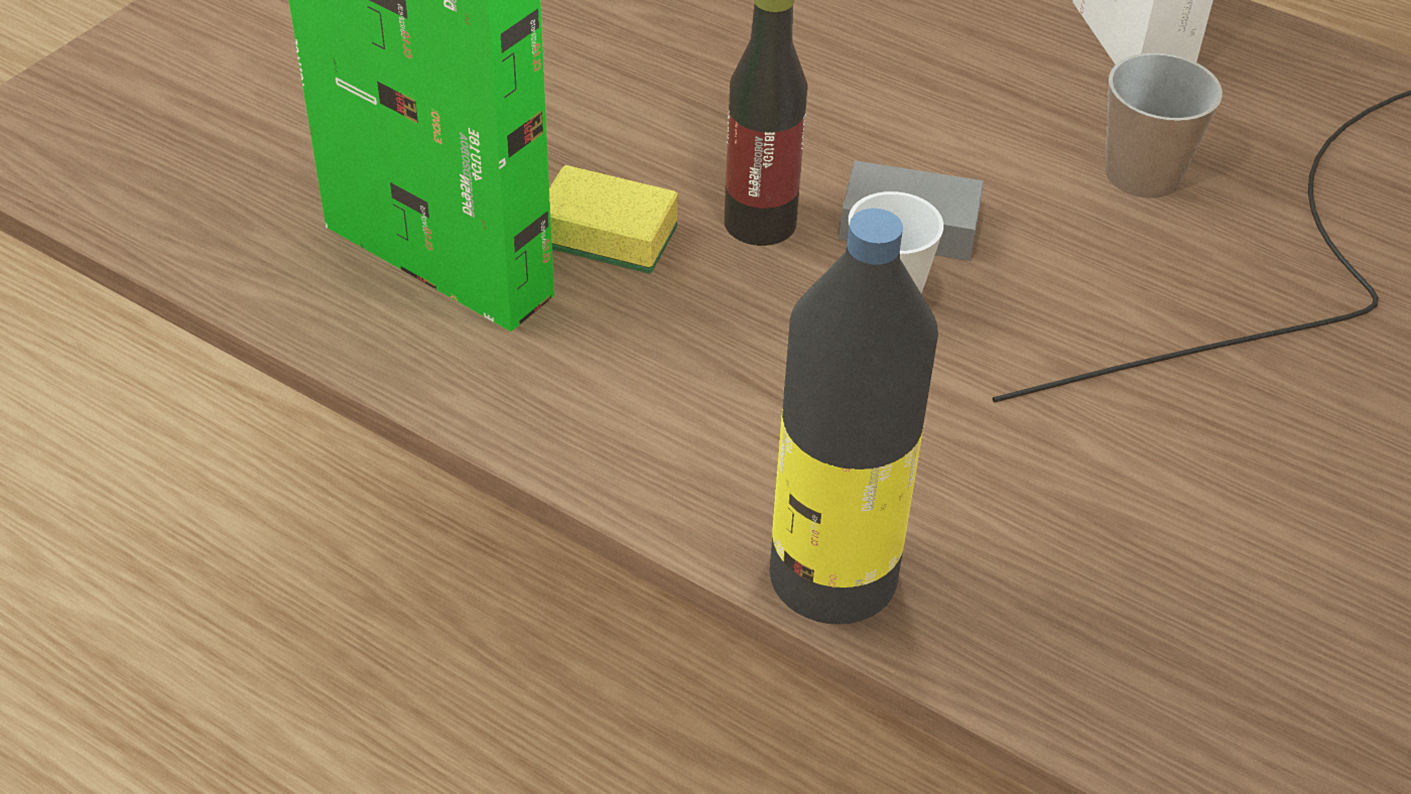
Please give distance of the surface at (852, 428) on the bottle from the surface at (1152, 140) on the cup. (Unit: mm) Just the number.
538

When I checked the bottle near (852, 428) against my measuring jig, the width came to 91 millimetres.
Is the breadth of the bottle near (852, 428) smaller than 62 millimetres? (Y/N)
N

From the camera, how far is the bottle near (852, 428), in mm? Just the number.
1150

